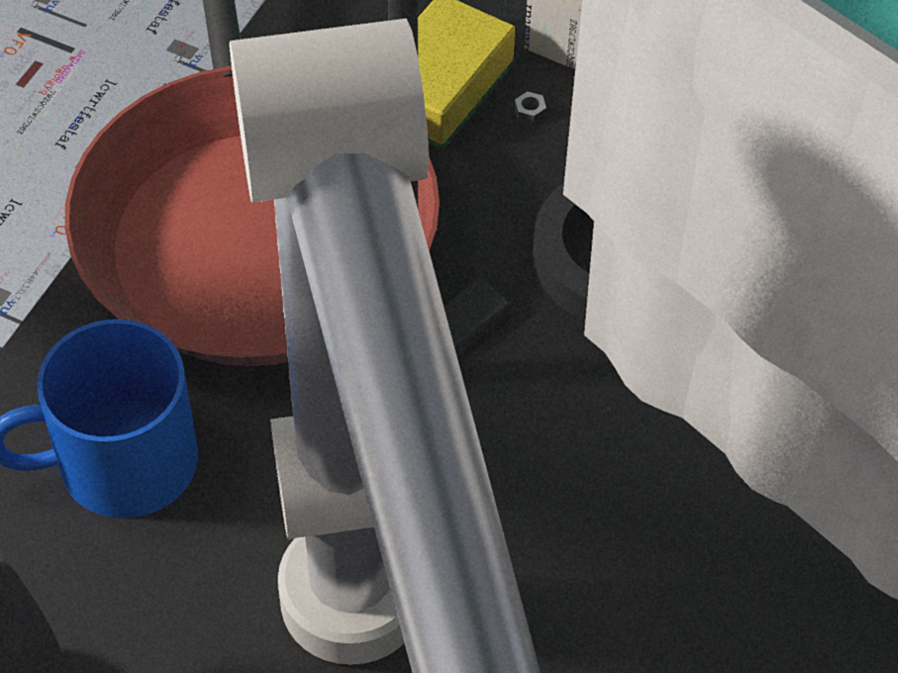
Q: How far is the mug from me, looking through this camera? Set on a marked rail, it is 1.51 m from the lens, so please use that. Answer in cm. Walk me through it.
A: Depth ≈ 151.0 cm (your figure)
No estimate is needed, so the answer is 151.0 cm.
